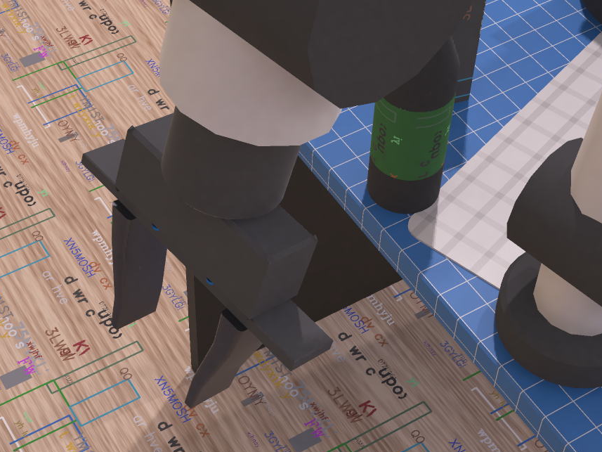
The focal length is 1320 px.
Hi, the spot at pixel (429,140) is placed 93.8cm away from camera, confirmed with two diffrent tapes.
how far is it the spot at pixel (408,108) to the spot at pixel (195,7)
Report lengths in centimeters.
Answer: A straight line from the spot at pixel (408,108) to the spot at pixel (195,7) would be 52.4 cm long.
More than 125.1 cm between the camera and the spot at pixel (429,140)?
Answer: nope
